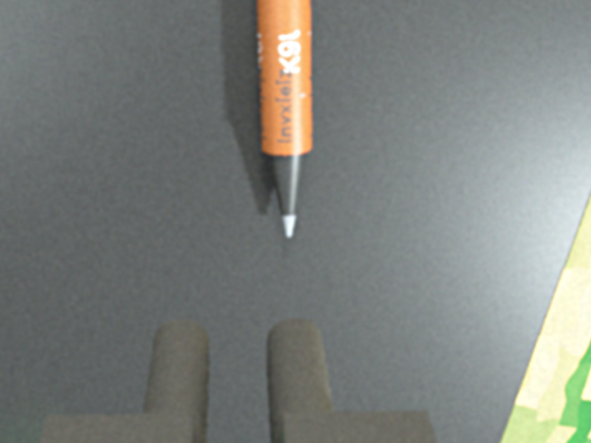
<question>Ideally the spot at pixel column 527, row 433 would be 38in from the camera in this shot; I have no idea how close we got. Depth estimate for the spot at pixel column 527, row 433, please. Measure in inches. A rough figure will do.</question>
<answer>43in</answer>
